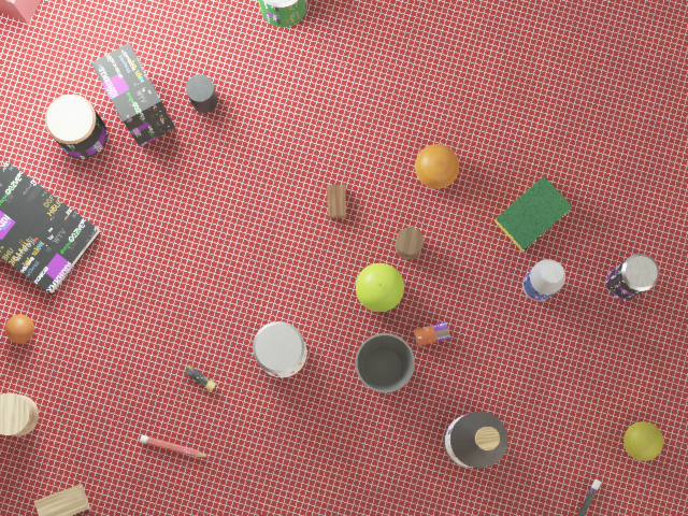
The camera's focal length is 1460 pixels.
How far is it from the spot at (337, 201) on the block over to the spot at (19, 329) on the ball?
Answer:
approximately 0.5 metres
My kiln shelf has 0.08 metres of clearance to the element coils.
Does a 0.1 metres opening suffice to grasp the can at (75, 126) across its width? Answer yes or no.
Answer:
yes
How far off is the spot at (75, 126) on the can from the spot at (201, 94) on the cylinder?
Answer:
approximately 0.19 metres
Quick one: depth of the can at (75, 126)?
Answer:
approximately 2.12 metres
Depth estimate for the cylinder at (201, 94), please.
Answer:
approximately 2.16 metres
